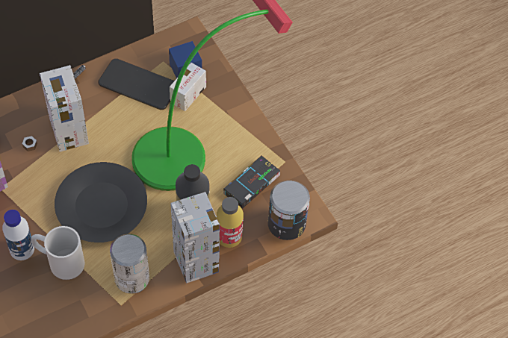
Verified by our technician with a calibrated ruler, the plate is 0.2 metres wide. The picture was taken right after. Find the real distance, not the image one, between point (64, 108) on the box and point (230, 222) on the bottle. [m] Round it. 0.4
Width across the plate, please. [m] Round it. 0.2
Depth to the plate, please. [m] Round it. 2.5
